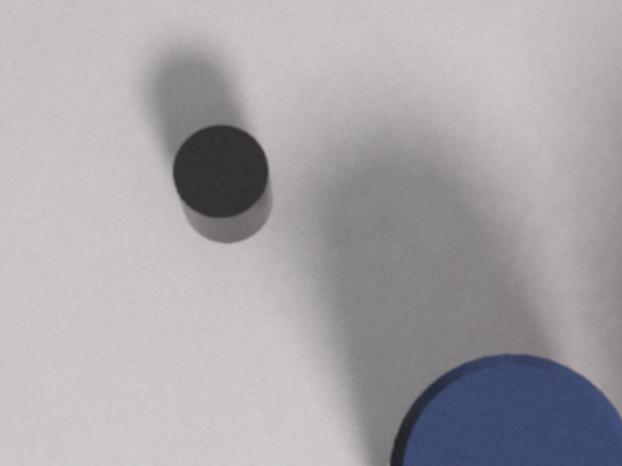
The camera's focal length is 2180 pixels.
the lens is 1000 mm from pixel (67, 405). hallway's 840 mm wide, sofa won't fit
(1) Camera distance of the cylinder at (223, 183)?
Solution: That's 964 mm.
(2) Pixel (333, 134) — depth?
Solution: 1025 mm.
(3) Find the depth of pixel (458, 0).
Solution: It's 1037 mm away.
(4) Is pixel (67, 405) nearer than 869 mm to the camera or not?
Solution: No.
